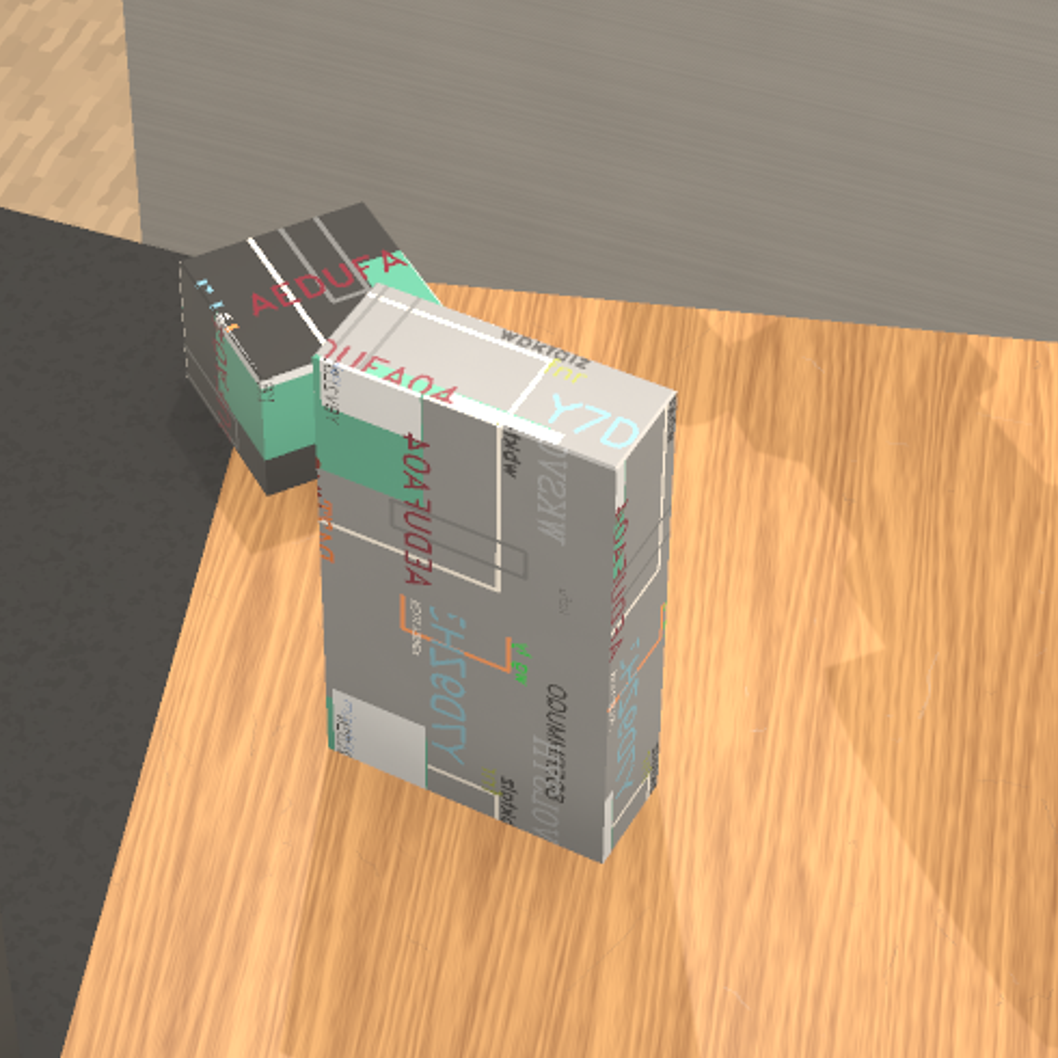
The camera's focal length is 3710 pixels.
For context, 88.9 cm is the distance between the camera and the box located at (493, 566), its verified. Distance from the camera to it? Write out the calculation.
Depth = 88.9 cm (your figure)
There's nothing to calculate: the depth is 88.9 cm.
